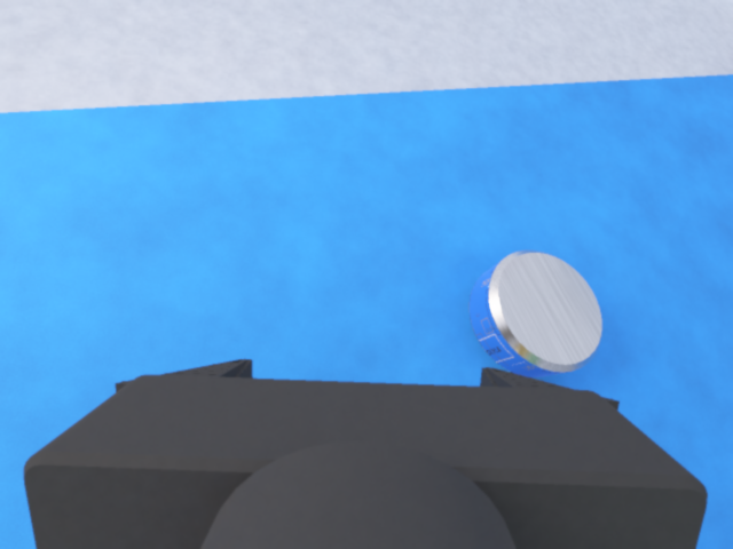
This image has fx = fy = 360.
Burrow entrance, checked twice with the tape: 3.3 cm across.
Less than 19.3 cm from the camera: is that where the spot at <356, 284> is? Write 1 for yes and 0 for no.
0
